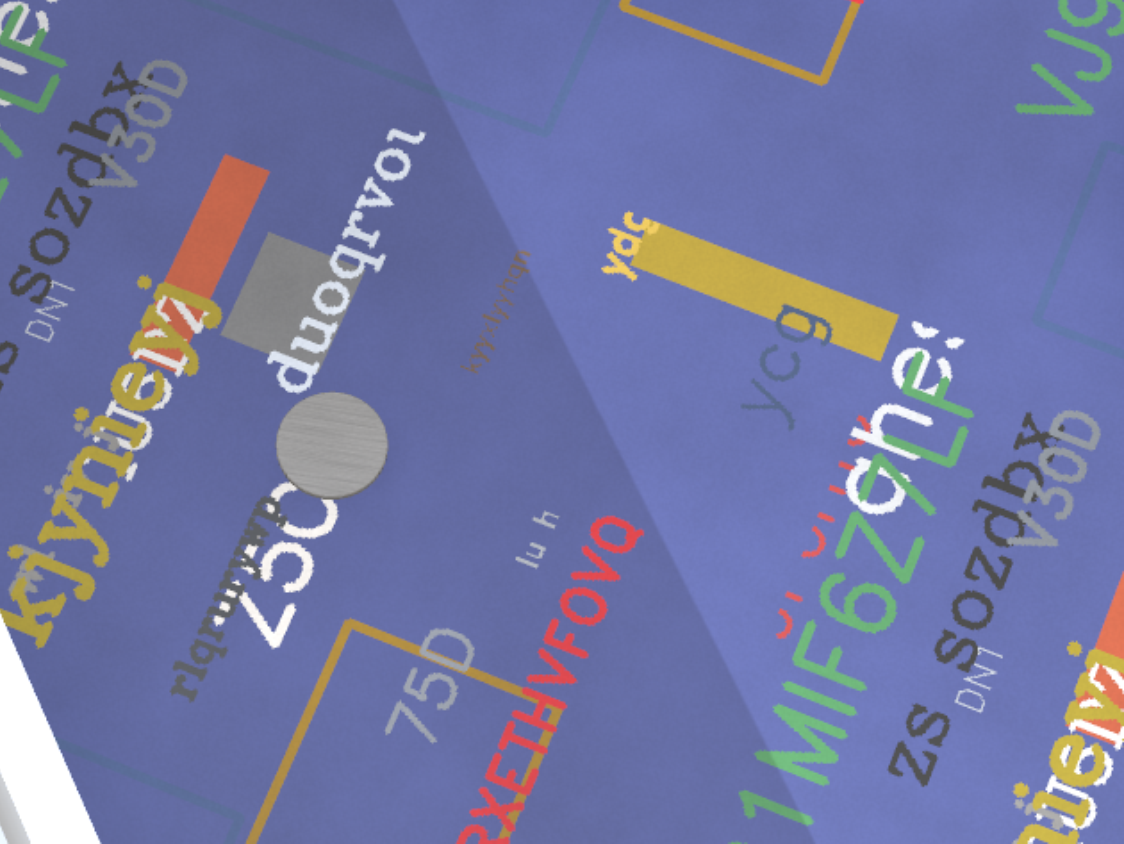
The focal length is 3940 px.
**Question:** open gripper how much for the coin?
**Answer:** 0.023 m.

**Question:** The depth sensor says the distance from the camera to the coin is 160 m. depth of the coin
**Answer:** About 0.839 m, going by the photo. Is 160 m a typo?

